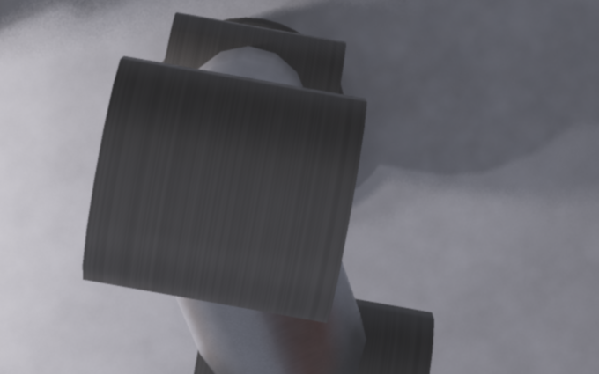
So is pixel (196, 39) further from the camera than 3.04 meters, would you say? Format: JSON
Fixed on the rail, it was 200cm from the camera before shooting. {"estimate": false}
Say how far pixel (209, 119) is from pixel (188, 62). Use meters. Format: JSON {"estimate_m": 0.615}
